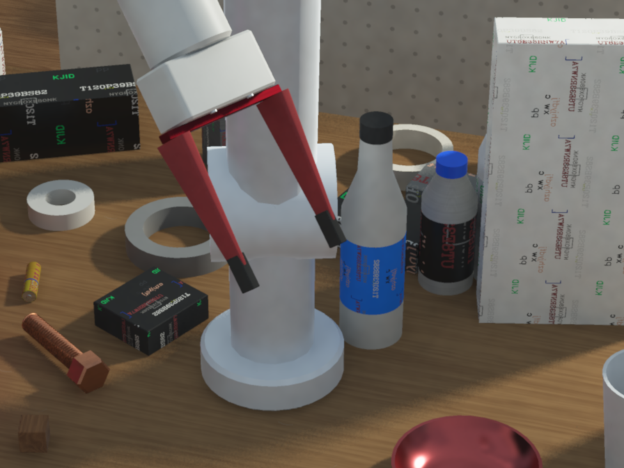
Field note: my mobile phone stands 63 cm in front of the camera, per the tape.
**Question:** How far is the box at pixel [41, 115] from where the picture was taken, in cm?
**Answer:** 207 cm

